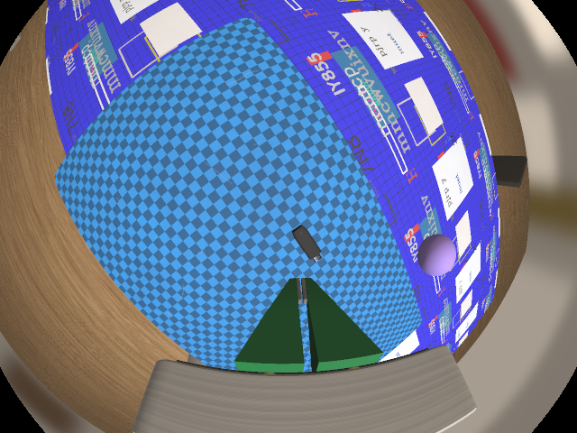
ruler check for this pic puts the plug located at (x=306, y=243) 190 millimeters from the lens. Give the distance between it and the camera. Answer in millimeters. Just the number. 190
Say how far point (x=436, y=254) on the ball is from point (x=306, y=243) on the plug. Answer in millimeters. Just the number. 165
